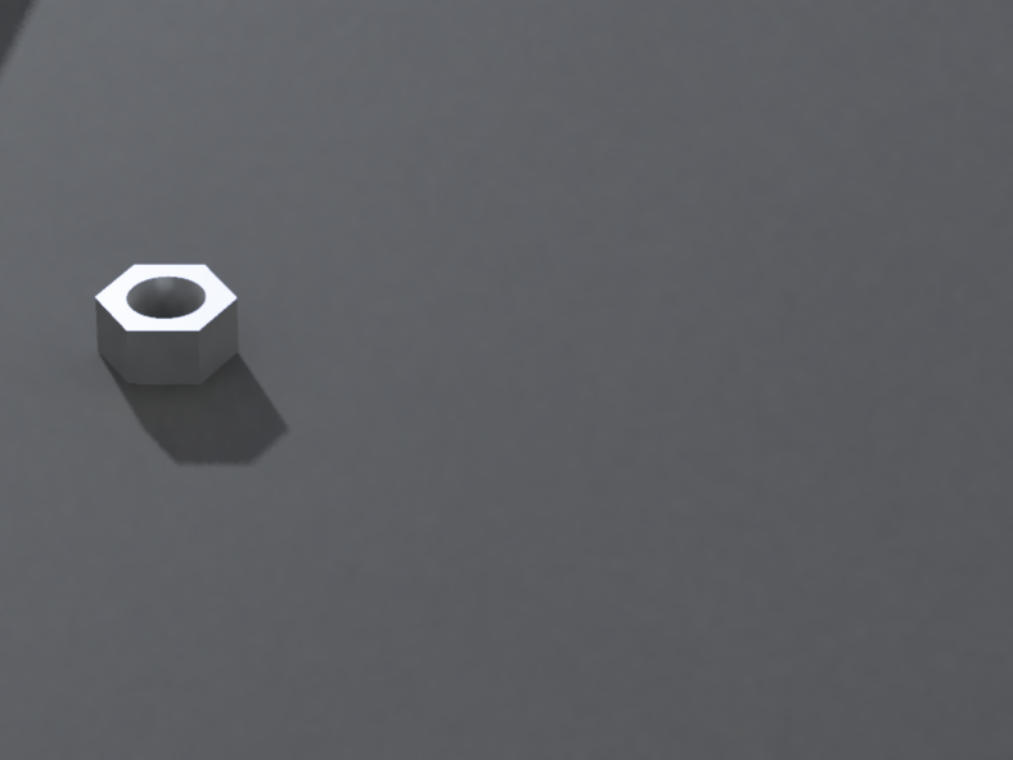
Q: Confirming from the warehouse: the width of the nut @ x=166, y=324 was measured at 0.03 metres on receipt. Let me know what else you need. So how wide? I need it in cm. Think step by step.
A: Physical size ~ 3.0 cm (as stated)
No estimate is needed, so the answer is 3.0 cm.
